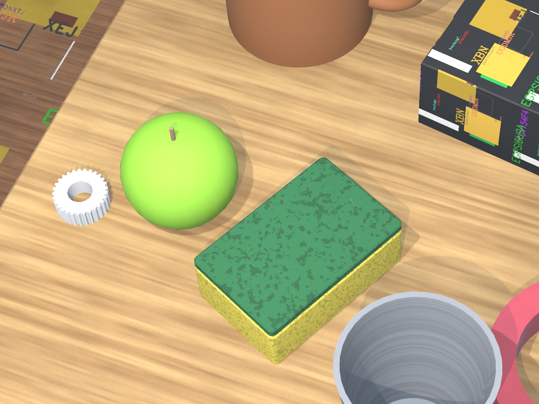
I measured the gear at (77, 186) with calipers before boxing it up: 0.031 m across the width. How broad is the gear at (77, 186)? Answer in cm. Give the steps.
Actual size = 3.1 cm, as given
So the width is 3.1 cm.
